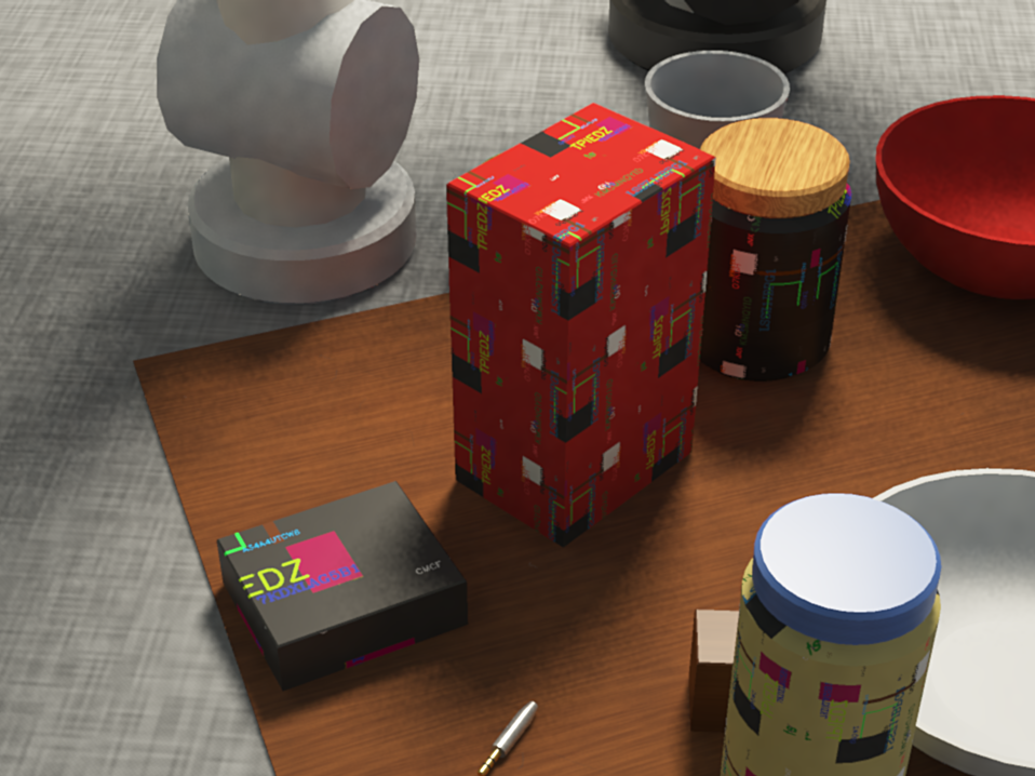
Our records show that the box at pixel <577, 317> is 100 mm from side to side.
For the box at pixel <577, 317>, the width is 100 mm.
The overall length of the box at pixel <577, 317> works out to 166 mm.
